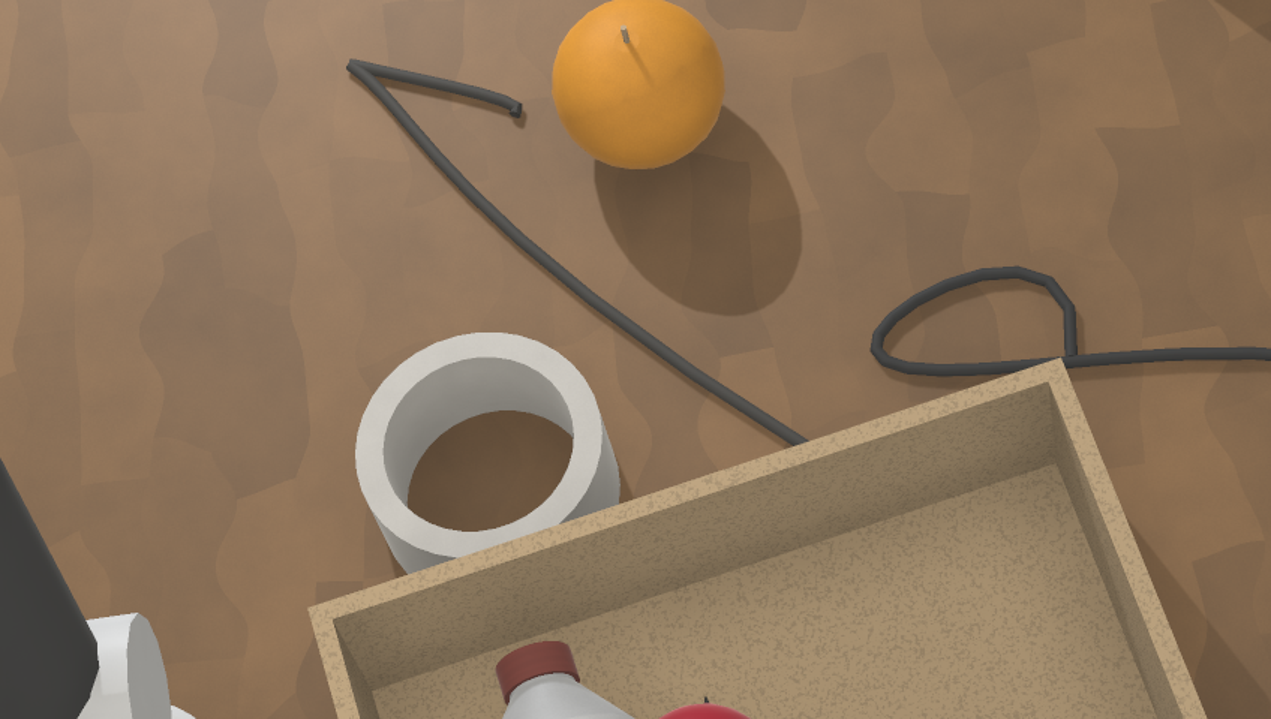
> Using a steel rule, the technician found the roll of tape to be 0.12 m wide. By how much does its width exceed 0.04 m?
Going by the figure you gave, it's 0.08 m.
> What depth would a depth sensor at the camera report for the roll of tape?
1.8 m.
